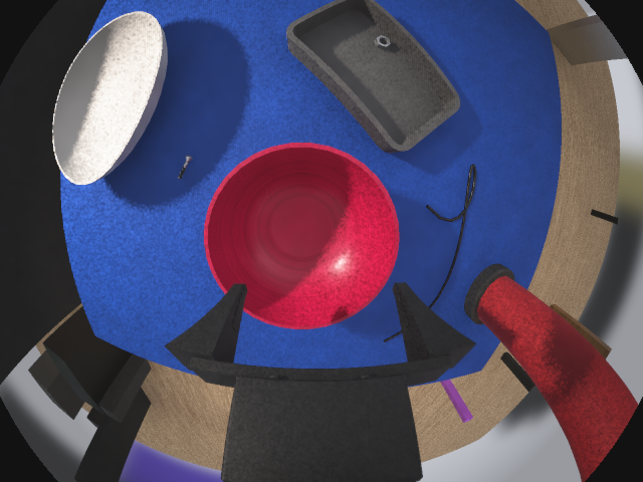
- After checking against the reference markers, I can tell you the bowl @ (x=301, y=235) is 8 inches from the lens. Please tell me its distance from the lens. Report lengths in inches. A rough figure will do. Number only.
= 8
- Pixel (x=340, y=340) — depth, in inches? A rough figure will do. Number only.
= 10
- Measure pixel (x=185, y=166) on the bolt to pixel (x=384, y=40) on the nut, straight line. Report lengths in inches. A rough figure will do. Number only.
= 9
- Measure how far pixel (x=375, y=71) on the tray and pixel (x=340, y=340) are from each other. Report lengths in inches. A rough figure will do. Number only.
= 12
